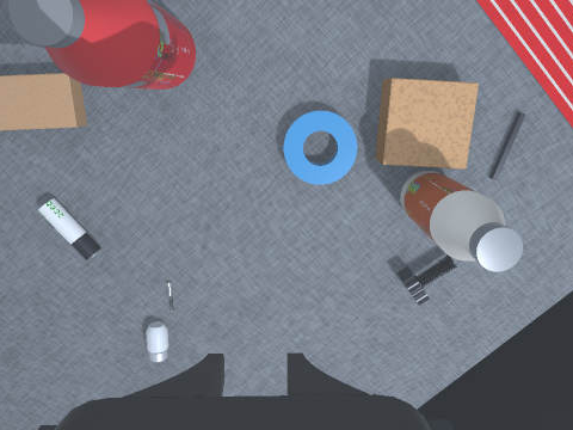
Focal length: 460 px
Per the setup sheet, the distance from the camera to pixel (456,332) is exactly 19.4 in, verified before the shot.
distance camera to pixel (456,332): 19.4 in.
